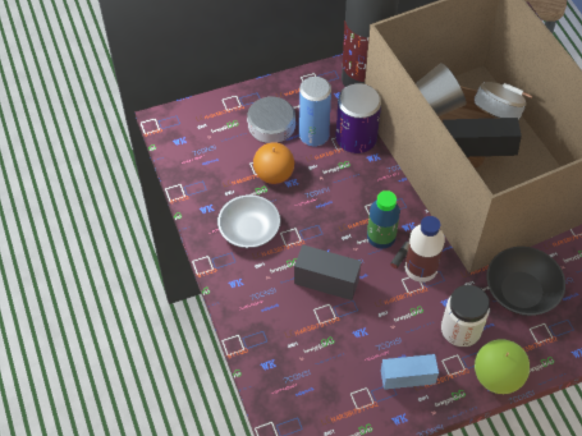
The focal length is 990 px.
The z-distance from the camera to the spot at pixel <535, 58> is 1.67 meters.
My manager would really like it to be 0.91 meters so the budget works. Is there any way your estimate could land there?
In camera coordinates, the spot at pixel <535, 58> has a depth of 1.67 meters.
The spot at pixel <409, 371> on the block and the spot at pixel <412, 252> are 0.19 meters apart.
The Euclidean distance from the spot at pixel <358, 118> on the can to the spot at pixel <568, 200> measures 0.37 meters.
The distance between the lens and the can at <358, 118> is 1.66 meters.
